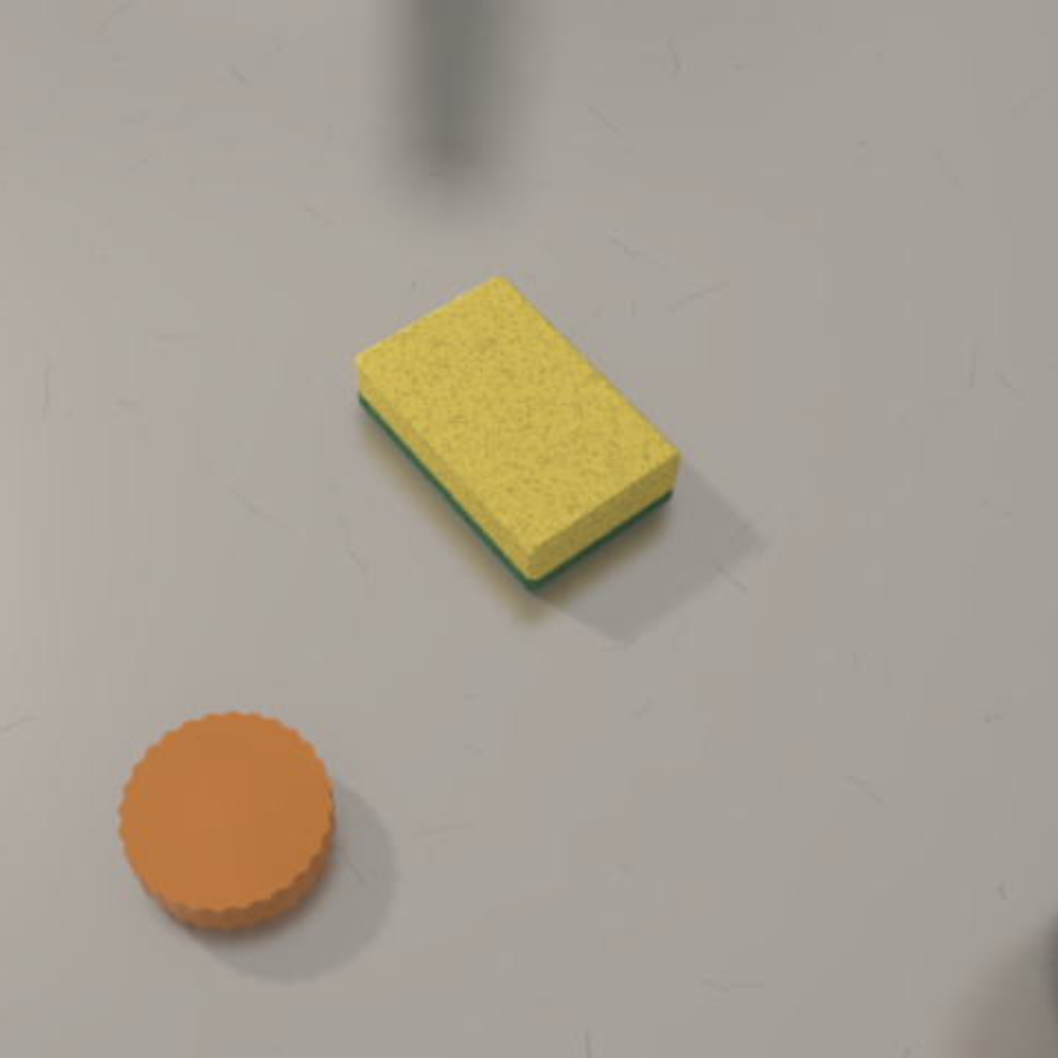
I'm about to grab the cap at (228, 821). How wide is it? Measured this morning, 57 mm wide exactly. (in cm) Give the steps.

True size = 5.7 cm (from the question)
So the width is 5.7 cm.
